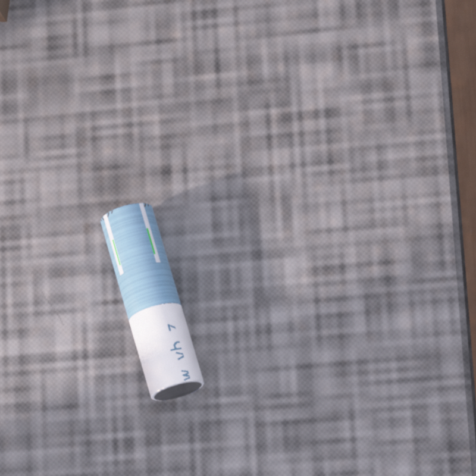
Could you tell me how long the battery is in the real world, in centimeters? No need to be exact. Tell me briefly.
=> around 7 cm
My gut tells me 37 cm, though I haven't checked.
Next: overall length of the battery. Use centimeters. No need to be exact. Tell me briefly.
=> Probably 7 cm.
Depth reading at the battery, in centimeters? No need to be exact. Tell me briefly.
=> Looks like 83 cm.
